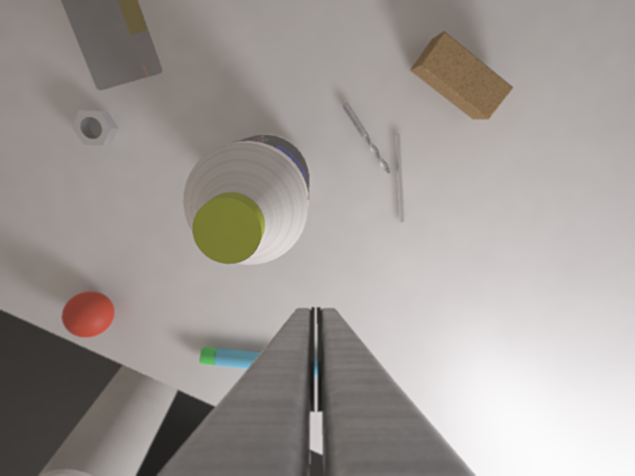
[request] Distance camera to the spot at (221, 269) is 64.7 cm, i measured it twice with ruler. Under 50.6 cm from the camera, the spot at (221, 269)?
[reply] No
